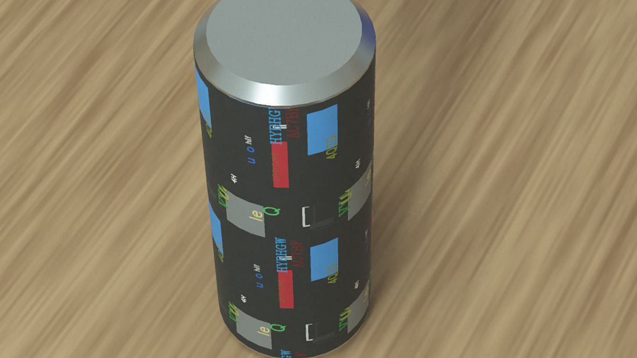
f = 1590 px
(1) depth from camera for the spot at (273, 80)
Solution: 0.444 m.
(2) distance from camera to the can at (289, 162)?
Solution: 0.461 m.
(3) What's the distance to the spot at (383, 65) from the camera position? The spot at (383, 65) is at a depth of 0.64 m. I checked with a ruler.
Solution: 0.64 m.
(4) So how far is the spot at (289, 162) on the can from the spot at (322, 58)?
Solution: 0.033 m.
